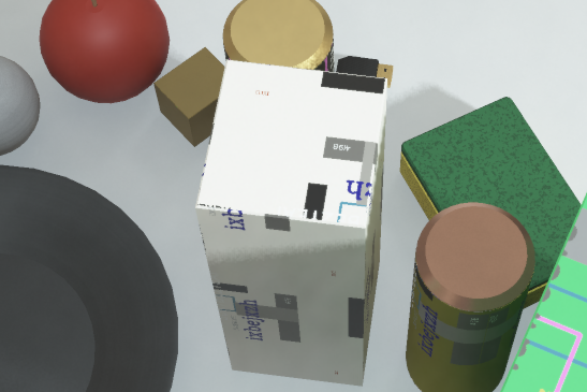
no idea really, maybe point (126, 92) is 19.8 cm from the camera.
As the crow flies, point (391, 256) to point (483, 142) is 8 cm.
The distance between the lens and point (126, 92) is 75.8 cm.
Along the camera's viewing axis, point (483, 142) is 73.4 cm out.
